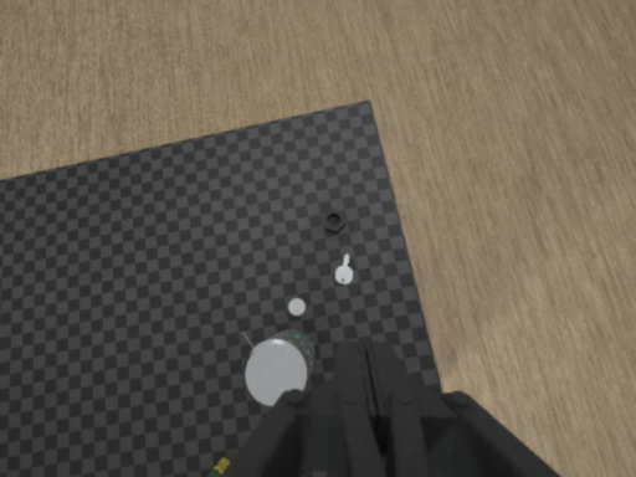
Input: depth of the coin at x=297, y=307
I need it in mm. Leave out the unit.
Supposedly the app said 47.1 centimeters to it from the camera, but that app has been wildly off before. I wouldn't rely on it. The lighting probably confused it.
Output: 450
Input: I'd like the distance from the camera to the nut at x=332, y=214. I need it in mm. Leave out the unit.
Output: 461
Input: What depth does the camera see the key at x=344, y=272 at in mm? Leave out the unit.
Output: 454
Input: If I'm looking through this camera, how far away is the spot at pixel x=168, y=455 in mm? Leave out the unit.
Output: 427
